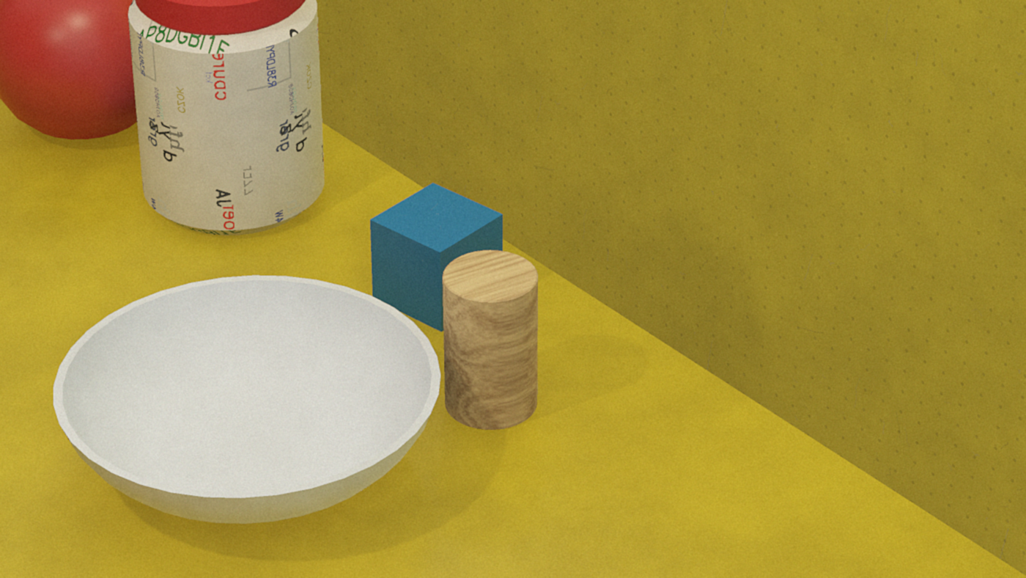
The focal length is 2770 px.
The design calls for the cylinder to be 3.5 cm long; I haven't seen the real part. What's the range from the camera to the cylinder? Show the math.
Physical span ≈ 6.2 cm
Endpoints: (490, 250), (490, 429)
Apparent span = 429 - 250 = 179 px
Depth = focal length × physical span / apparent span = 2770 × 6.2 / 179 = 95.9 cm
